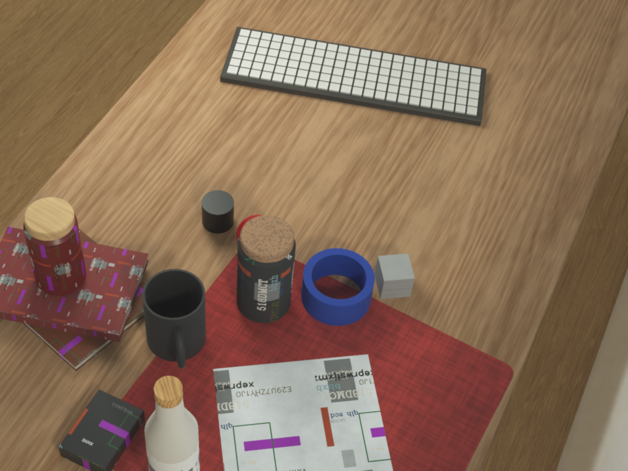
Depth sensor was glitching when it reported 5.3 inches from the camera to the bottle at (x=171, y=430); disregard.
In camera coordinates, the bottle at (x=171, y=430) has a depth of 44.6 inches.
